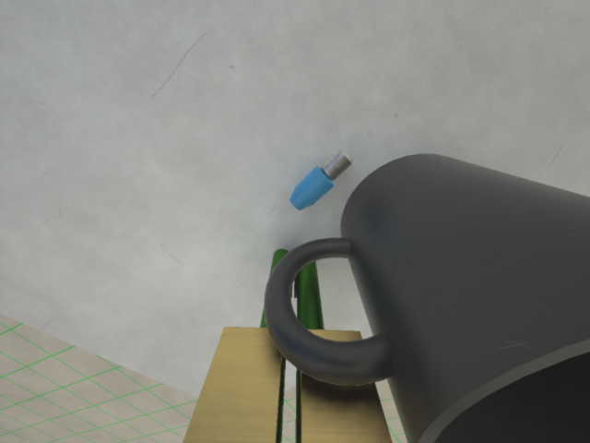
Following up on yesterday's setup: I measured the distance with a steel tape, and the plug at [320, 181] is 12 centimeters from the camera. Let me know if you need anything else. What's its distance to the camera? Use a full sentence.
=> The camera is separated from the plug at [320, 181] by 12 centimeters.
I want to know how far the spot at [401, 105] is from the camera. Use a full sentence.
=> Seen from the camera, the spot at [401, 105] lies at a depth of 11.6 centimeters.
